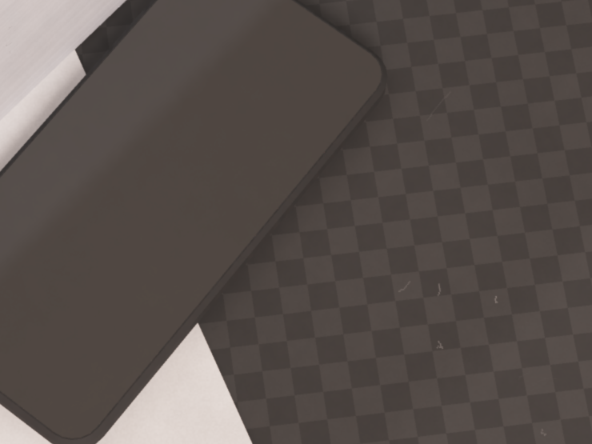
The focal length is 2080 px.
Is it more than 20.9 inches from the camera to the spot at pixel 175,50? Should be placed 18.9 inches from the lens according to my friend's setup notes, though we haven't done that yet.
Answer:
Yes
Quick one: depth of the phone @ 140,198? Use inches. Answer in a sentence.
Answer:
The z-distance from the camera to the phone @ 140,198 is 24.8 inches.
